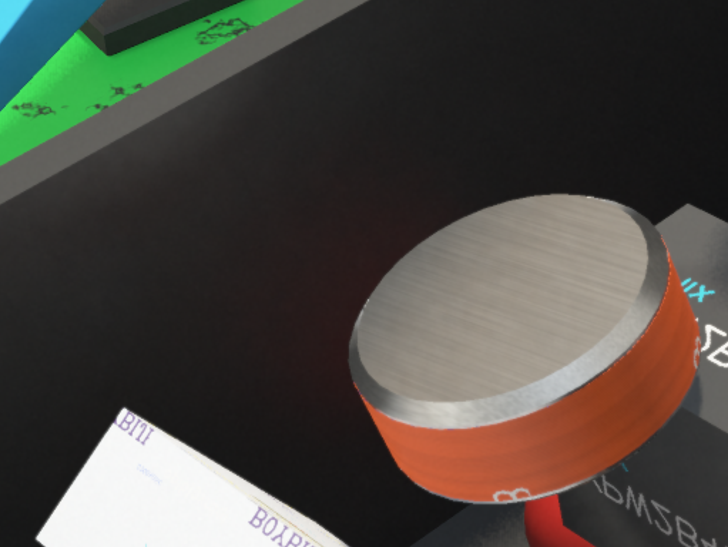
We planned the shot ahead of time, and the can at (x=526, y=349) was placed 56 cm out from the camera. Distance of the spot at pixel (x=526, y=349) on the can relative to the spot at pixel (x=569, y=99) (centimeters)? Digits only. 17.7
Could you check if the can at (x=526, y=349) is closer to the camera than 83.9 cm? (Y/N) Y
